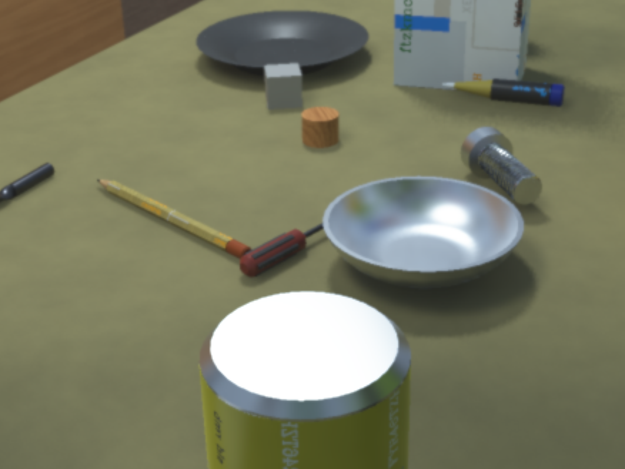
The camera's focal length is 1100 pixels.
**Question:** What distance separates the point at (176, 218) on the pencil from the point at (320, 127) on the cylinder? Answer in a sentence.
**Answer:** I'd say 0.143 m.

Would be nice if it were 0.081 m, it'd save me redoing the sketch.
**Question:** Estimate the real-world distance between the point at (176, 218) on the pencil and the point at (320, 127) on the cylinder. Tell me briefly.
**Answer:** Close to 0.143 m.

